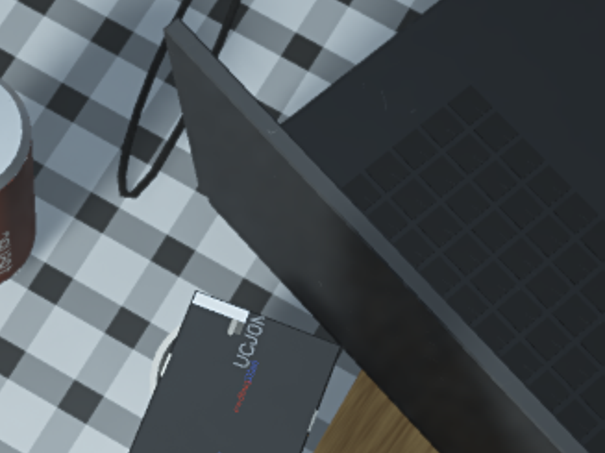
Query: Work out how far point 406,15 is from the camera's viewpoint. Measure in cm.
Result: 107.7 centimetres.
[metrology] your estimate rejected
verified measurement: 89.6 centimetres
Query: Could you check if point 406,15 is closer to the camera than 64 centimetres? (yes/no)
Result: No.
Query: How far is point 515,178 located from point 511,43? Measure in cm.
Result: 6.2 centimetres.
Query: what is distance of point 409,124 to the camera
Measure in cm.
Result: 86.6 centimetres.
